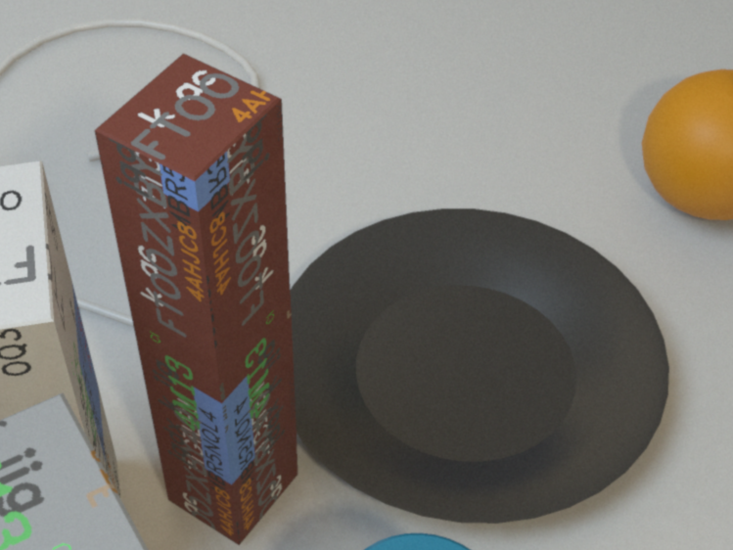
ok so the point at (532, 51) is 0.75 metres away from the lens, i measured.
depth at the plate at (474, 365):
0.6 metres
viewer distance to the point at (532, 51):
0.75 metres
